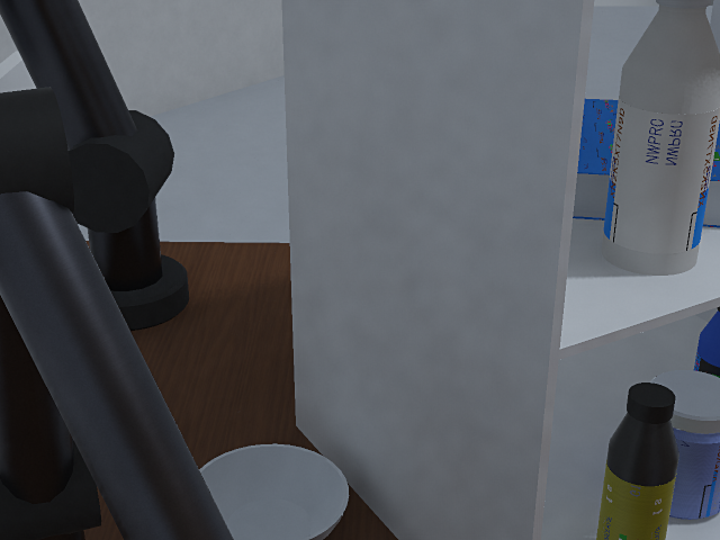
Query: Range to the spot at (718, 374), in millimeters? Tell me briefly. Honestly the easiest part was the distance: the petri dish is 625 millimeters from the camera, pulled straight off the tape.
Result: It's 857 millimeters away.
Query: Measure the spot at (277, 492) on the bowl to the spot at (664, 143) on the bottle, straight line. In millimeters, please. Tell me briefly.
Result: Around 411 millimeters.
